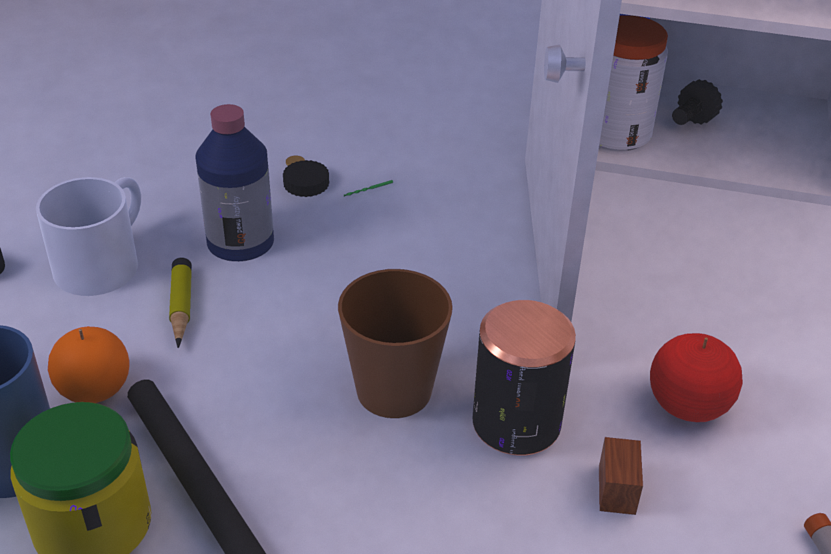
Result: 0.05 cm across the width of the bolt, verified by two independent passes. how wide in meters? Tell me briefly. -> About 0.05 m, going by the photo. Is 0.05 cm a typo?
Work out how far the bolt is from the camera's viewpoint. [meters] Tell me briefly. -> Looks like 1.224 m.
